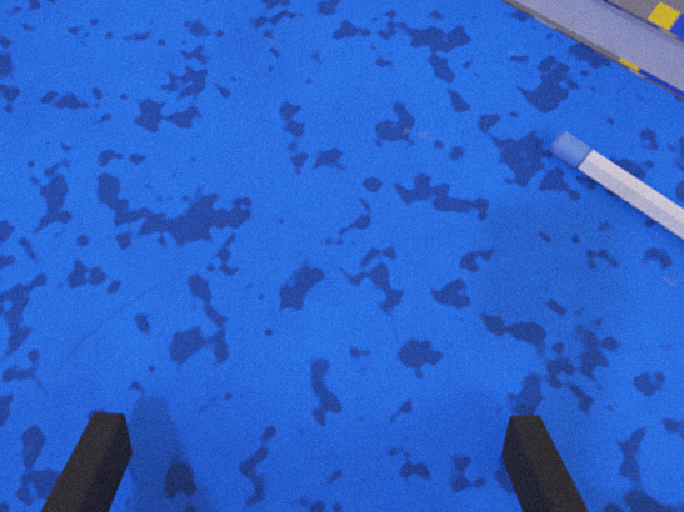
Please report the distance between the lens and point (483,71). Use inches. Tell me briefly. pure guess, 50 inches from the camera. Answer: 7.2 inches.
